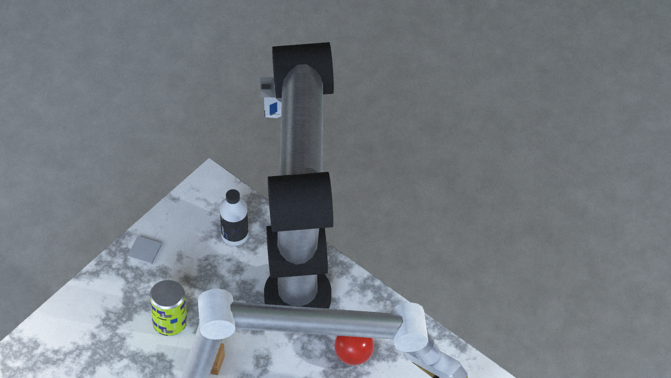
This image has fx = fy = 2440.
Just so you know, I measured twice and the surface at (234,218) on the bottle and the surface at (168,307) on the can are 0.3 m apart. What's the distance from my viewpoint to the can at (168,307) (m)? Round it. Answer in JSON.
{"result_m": 5.7}

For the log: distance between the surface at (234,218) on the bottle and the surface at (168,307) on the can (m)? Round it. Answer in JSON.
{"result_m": 0.3}

